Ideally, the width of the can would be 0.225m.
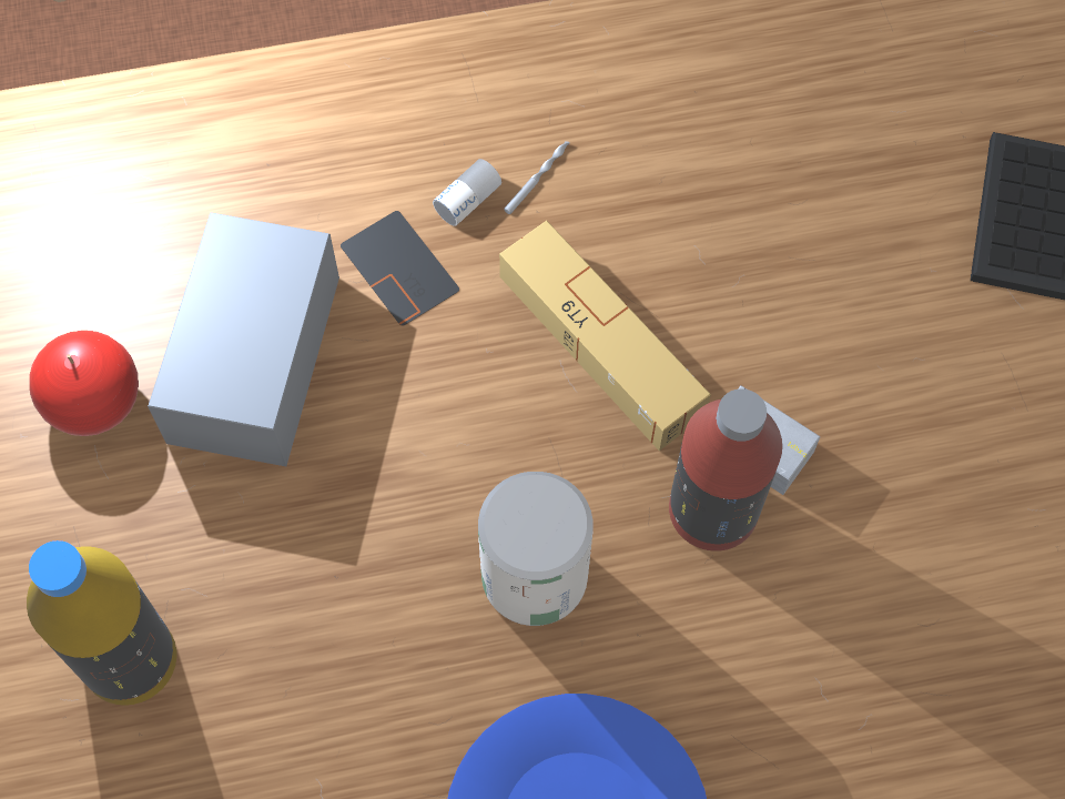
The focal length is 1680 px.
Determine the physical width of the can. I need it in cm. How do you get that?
Depth ≈ 106.9 cm
Edges: (479, 548), (590, 548)
Size in pixels = 590 - 479 = 111 px
Physical size = depth × size in pixels / focal length = 106.9 × 111 / 1680 = 7.1 cm
